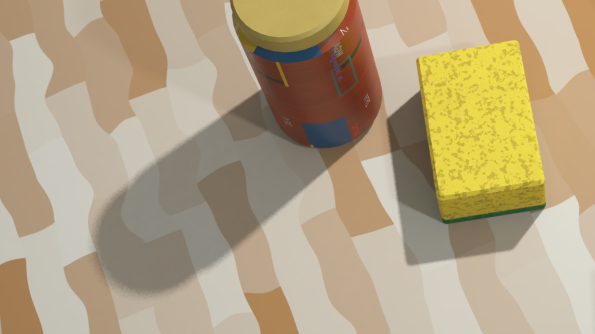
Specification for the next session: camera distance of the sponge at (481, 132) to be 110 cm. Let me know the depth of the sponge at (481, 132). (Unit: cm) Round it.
78
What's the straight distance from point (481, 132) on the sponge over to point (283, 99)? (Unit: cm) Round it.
12
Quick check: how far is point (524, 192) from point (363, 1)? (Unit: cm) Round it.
18
